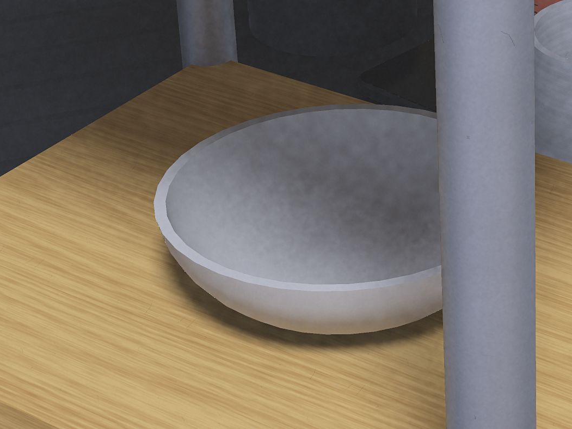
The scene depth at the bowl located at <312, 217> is 0.595 meters.
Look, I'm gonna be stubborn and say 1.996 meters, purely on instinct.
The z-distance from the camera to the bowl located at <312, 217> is 0.595 meters.
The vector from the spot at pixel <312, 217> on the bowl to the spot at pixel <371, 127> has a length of 0.03 meters.
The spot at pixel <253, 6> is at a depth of 1.129 meters.
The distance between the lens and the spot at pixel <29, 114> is 1.079 meters.
